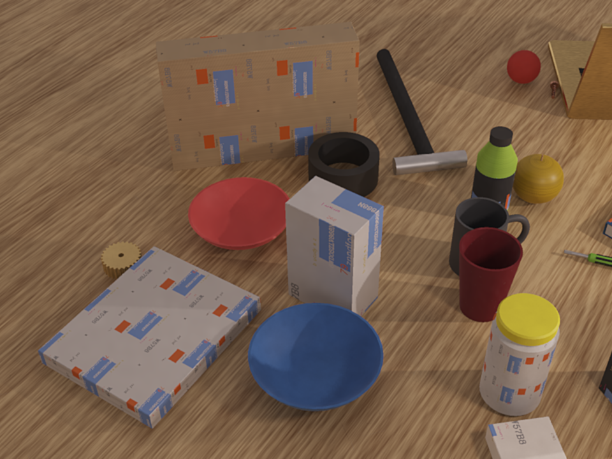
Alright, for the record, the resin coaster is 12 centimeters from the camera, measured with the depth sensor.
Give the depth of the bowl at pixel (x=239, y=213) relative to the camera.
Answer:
Approximately 126 centimeters.
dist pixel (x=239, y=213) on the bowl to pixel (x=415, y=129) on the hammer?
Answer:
Straight line: 32 centimeters.
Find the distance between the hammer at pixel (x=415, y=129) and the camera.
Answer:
Estimated at 136 centimeters.
